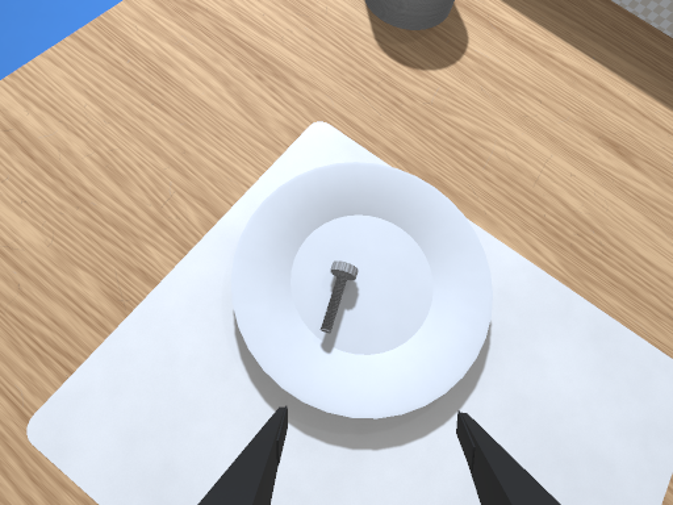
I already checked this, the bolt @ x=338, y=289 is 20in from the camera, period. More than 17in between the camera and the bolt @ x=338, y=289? yes
